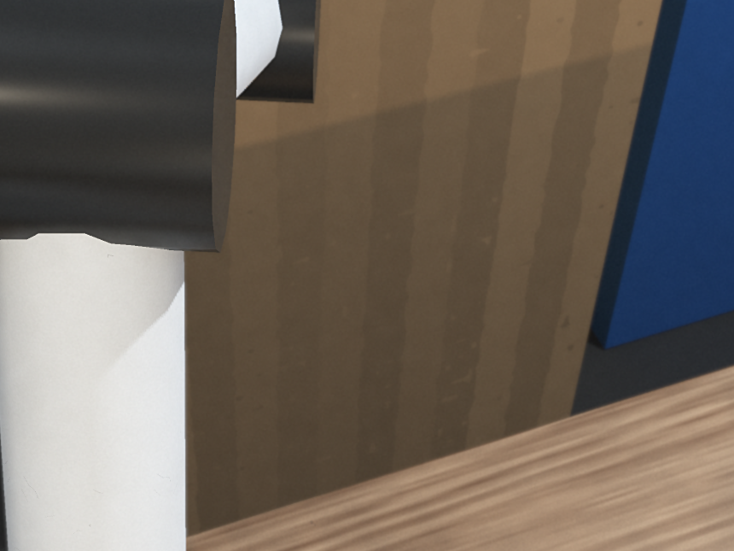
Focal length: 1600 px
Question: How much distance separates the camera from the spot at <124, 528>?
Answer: Approx. 464 millimeters.

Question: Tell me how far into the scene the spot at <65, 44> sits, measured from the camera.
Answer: Approx. 398 millimeters.

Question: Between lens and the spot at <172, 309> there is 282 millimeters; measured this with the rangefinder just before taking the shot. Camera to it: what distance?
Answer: 282 millimeters.

